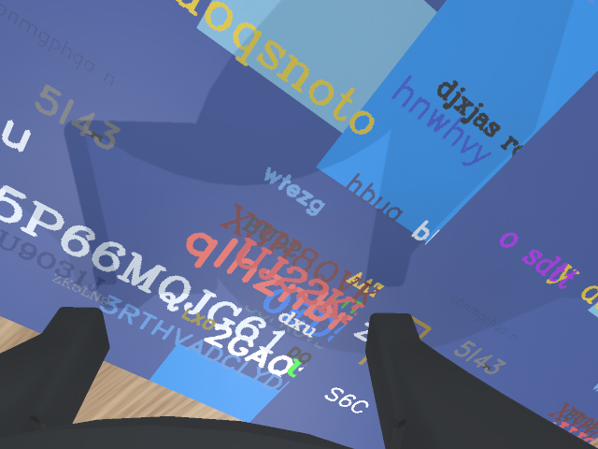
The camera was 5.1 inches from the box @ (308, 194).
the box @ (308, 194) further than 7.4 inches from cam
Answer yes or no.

no

